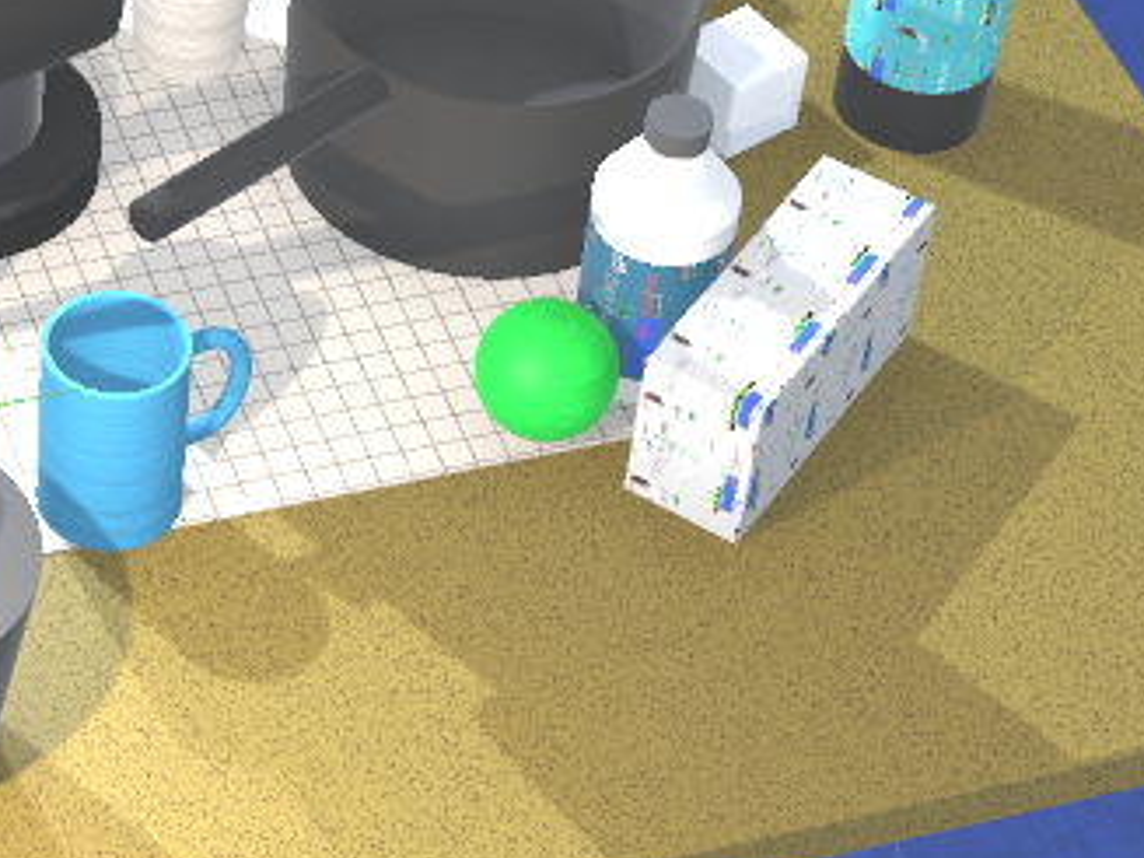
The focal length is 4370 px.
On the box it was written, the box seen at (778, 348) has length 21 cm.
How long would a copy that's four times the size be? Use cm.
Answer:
84
